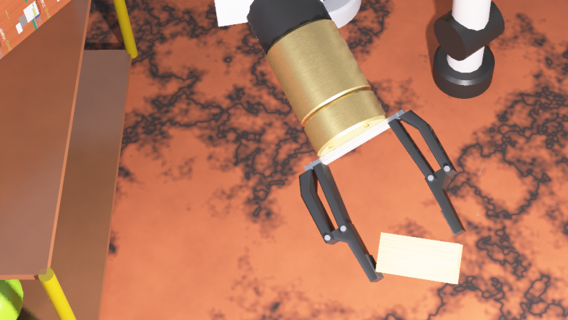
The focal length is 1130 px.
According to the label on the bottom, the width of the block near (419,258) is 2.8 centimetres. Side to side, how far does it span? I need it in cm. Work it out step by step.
Physical size ≈ 2.8 cm (given)
So the width is 2.8 cm.
